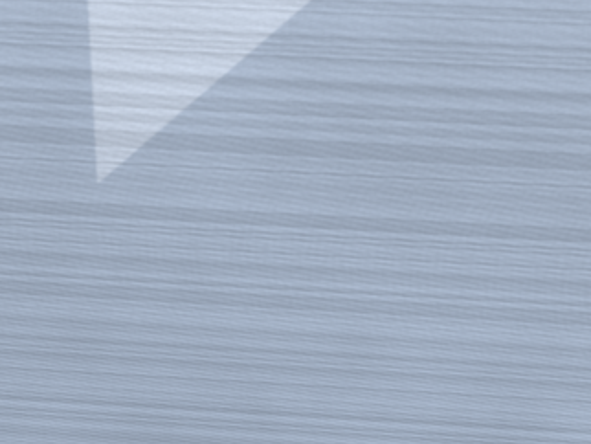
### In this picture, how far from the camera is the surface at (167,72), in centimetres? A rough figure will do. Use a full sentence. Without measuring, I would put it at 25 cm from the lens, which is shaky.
Seen from the camera, the surface at (167,72) lies at a depth of 27 cm.

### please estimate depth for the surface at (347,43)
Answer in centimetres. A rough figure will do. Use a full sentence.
Along the camera's viewing axis, the surface at (347,43) is 26 cm out.

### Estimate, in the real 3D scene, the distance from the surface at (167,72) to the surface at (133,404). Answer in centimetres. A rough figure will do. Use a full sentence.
The straight-line distance between the surface at (167,72) and the surface at (133,404) is 6 cm.

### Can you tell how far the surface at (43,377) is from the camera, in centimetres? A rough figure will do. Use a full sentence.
In camera coordinates, the surface at (43,377) has a depth of 29 cm.

